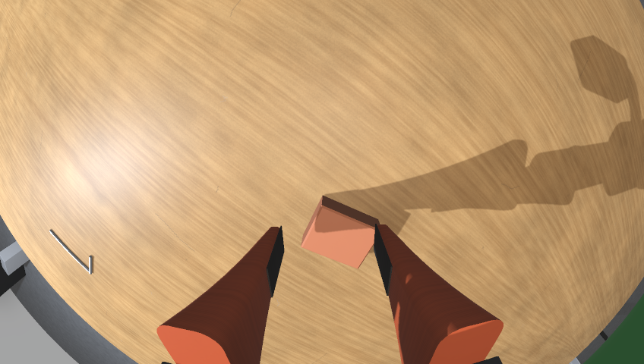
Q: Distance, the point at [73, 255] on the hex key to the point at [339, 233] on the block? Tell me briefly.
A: ~11.2 in
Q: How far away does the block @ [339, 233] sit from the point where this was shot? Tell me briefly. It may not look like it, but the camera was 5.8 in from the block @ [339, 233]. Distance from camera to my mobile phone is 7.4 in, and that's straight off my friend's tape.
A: 5.8 in.
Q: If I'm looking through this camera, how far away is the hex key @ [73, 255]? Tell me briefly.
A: Depth: 7.5 in.
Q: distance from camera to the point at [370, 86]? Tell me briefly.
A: Depth: 5.4 in.
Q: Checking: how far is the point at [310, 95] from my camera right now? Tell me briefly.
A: The depth is 5.6 in.
